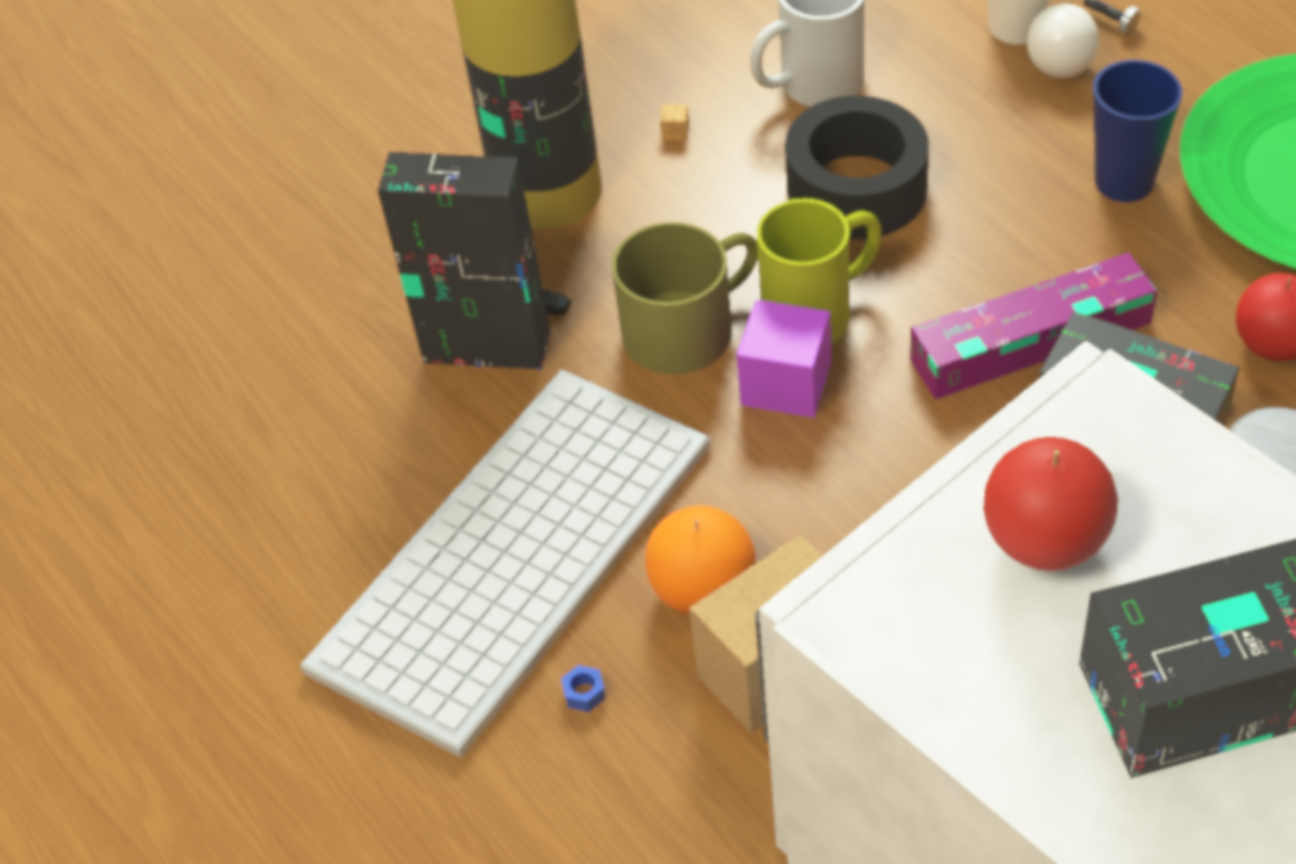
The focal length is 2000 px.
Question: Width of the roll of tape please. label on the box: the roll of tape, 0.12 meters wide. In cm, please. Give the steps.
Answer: True size ≈ 12.0 cm, as given
Answer: 12.0 cm
